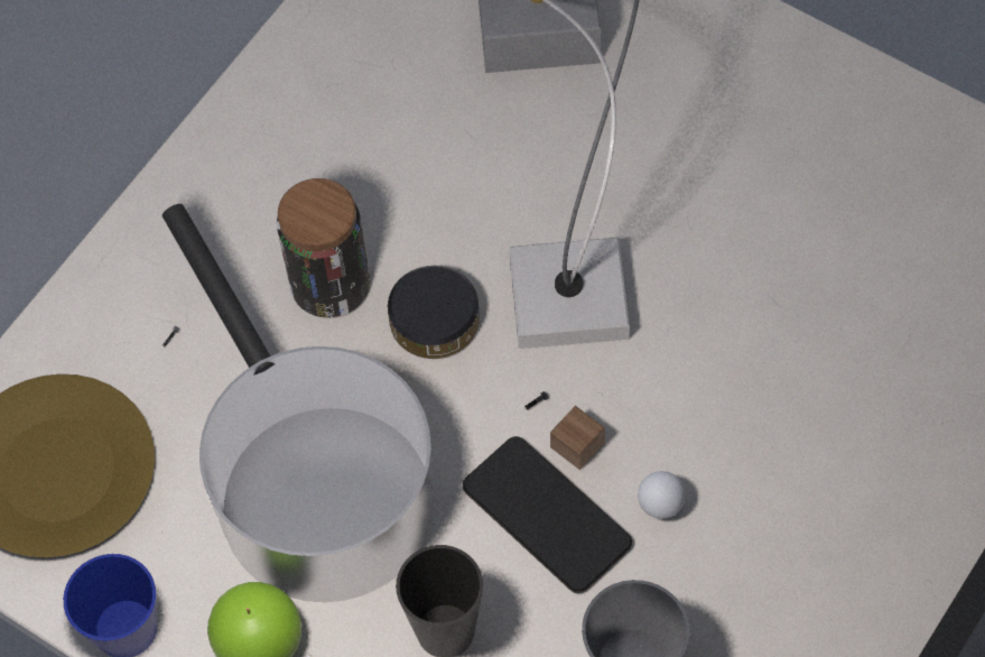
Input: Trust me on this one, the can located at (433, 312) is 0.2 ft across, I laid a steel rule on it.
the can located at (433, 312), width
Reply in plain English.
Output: Width-wise, the can located at (433, 312) comes in at 0.2 ft.
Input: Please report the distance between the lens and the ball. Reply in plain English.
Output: Measured from the camera, the ball is 4.6 ft away.
